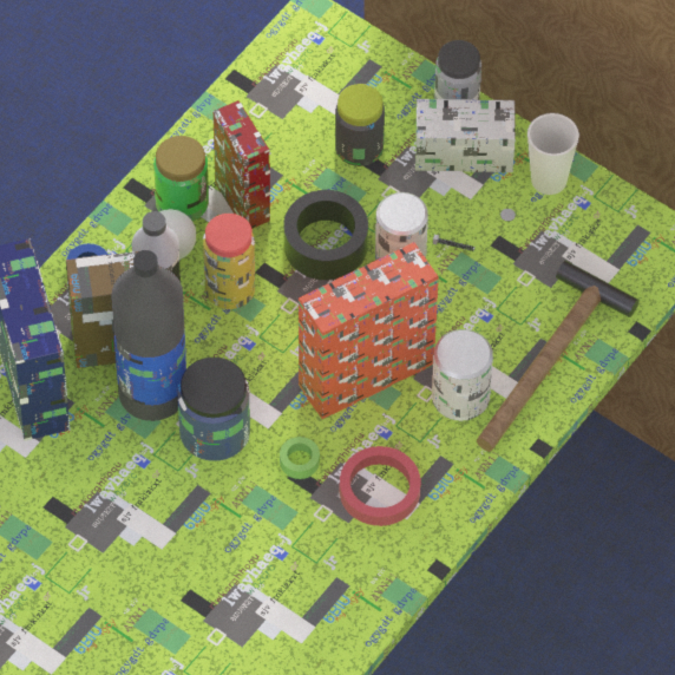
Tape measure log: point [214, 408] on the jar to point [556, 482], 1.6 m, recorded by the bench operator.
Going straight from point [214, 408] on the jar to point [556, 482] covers 1.6 m.
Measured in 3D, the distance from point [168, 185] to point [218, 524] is 0.6 m.
